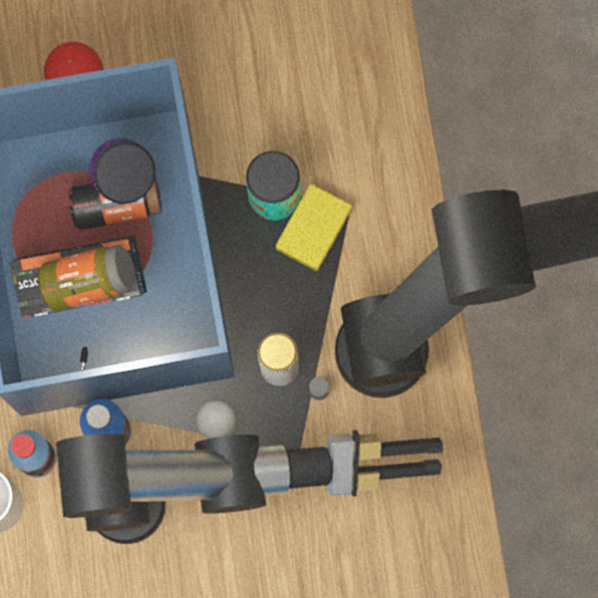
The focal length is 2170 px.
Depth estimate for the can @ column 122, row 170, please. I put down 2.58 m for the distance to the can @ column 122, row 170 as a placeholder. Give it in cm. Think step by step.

Real size ≈ 8.8 cm
Endpoints: (98, 147), (145, 194)
Size in pixels = sqrt((145 - 98)^2 + (194 - 147)^2) = 66 px
Depth = focal length * real size / size in pixels = 2170 * 8.8 / 66 = 289.3 cm
